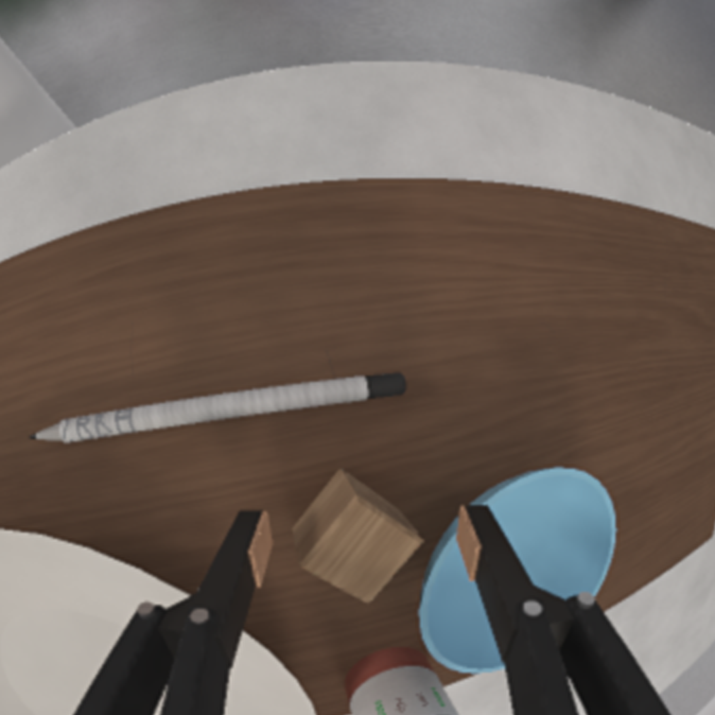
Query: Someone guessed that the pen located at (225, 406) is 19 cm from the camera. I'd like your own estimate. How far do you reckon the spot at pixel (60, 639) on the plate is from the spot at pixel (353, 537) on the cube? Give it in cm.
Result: 15.8 cm
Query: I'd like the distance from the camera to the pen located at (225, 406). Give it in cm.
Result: 13 cm
